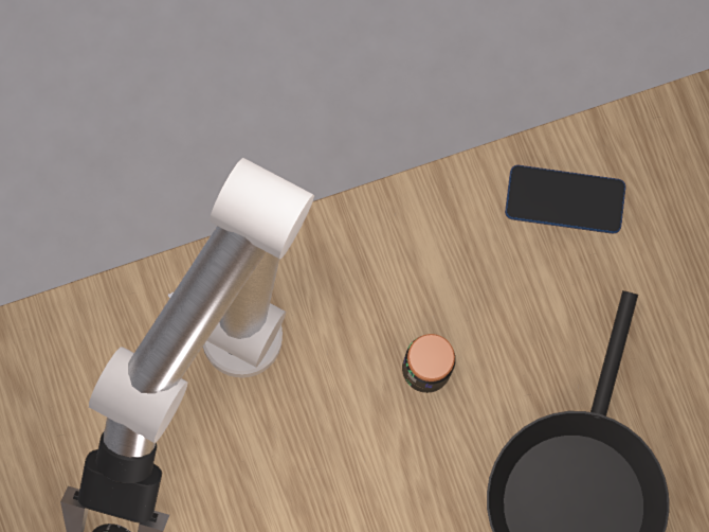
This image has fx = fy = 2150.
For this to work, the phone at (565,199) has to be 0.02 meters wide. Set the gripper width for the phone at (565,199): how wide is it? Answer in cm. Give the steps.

Distance from the camera ≈ 294.4 cm
Edges: (561, 225), (569, 172)
Size in the image = sqrt((569 - 561)^2 + (225 - 172)^2) = 54 px
True size = distance from the camera * size in the image / focal length = 294.4 * 54 / 2150 = 7.4 cm
